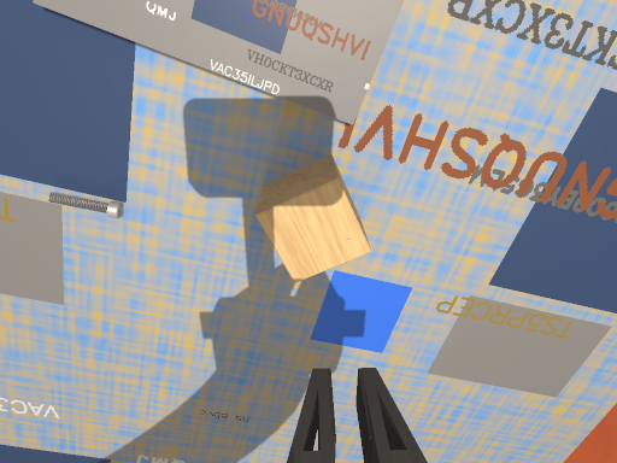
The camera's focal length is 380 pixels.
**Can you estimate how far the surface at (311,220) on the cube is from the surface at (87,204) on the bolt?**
Going straight from the surface at (87,204) on the bolt to the surface at (311,220) on the cube covers 5.2 inches.

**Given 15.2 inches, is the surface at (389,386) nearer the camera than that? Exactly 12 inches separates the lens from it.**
Yes

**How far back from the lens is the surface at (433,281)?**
The camera is separated from the surface at (433,281) by 10.2 inches.

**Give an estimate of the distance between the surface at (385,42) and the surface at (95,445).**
A straight line from the surface at (385,42) to the surface at (95,445) would be 15 inches long.

